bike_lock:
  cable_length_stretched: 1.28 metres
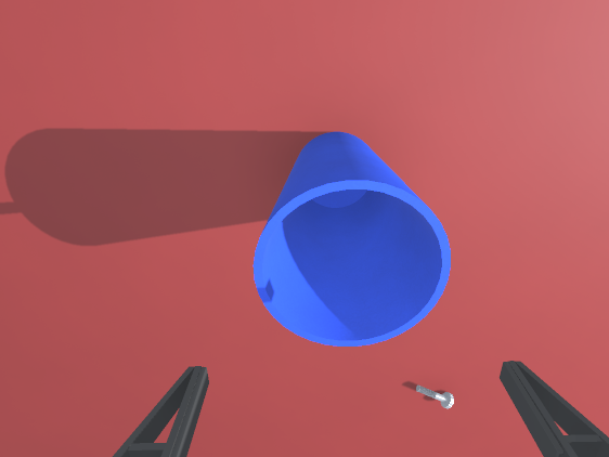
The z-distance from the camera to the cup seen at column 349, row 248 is 0.2 metres.
